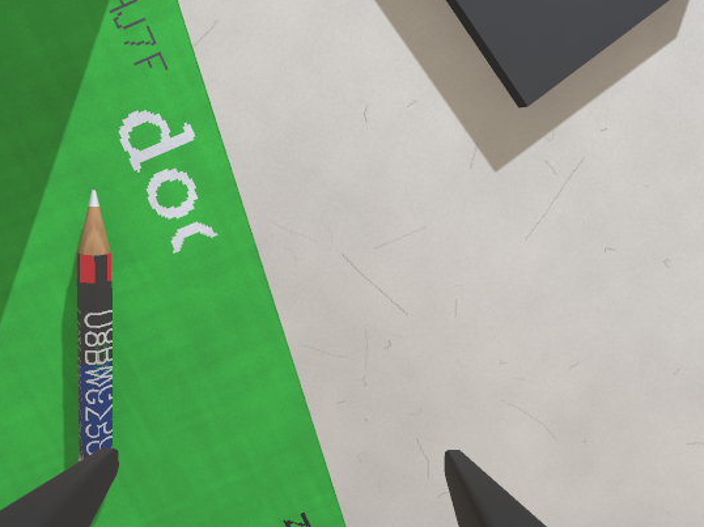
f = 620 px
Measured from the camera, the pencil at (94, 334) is 17.9 cm away.
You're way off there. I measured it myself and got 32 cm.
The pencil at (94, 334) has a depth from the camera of 32 cm.
